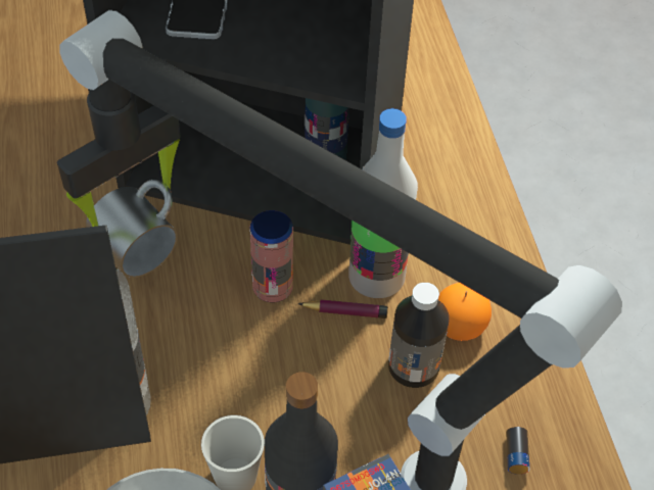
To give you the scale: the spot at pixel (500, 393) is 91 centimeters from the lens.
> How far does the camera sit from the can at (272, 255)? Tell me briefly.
121 centimeters.
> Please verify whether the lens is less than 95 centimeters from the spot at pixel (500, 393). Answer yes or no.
yes
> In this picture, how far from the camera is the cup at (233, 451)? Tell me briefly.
That's 116 centimeters.
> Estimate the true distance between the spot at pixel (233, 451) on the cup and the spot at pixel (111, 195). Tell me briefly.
It comes to 31 centimeters.
